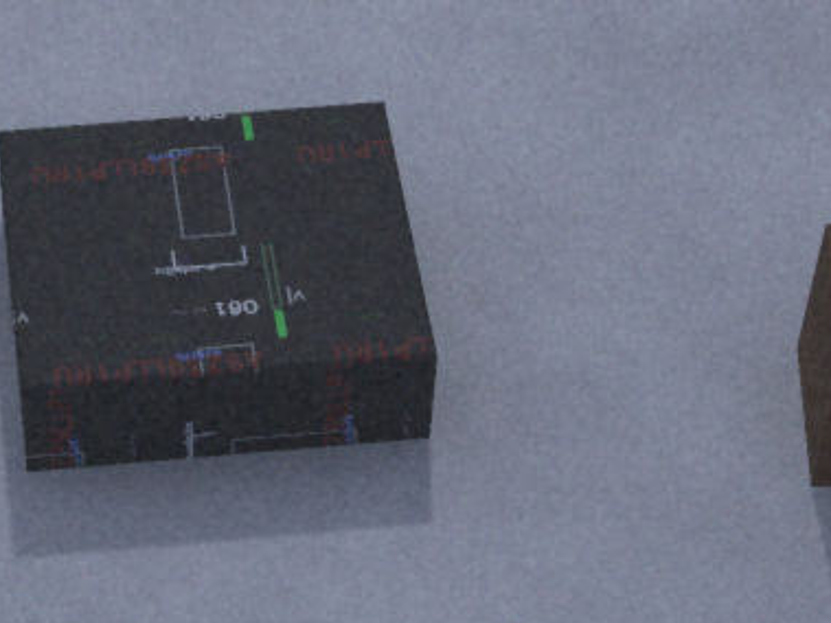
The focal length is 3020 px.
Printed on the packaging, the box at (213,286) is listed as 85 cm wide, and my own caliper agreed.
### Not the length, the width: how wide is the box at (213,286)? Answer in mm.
85 cm can't be right. It looks like about 85 mm.

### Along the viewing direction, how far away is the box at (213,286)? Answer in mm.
626 mm.

